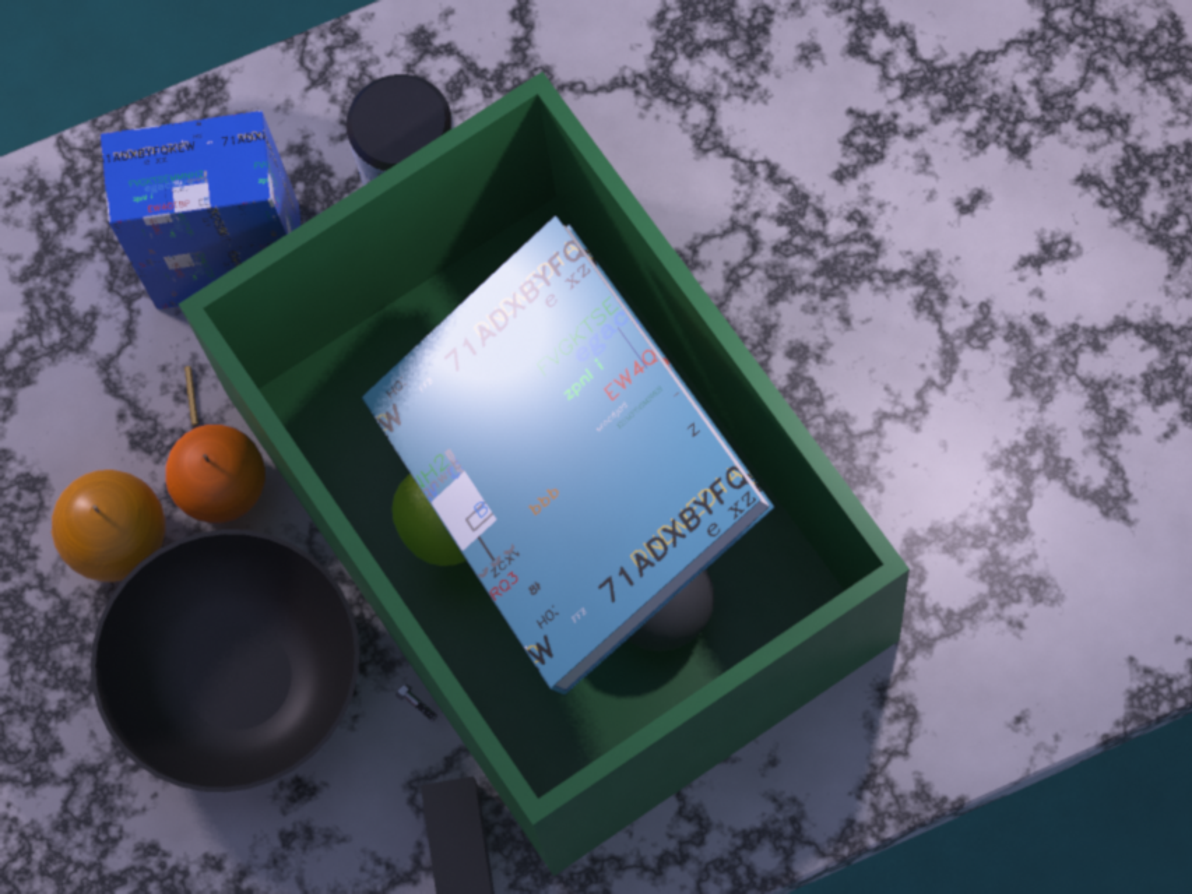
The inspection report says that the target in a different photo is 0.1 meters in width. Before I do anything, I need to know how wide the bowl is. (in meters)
Maybe 0.16 meters.
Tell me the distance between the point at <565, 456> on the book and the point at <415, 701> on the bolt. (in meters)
About 0.22 meters apart.
